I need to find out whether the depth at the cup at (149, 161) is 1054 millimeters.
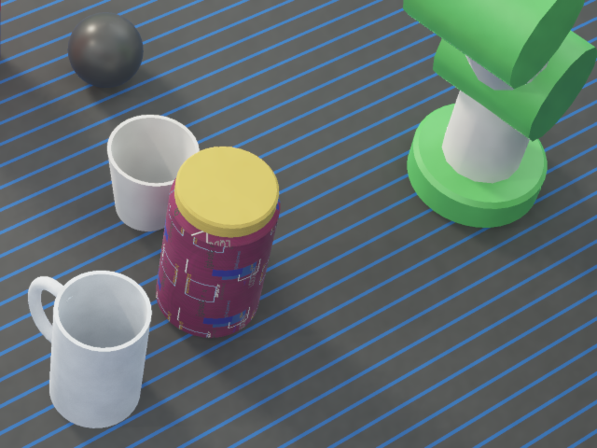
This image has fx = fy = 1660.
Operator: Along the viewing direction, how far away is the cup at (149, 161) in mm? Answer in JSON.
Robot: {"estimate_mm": 1412}
